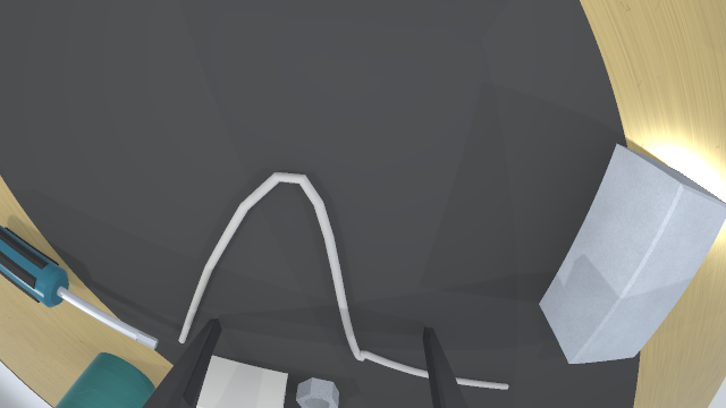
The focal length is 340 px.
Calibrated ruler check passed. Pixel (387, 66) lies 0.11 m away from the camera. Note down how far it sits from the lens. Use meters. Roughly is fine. 0.11
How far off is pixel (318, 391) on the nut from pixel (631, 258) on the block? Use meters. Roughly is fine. 0.18
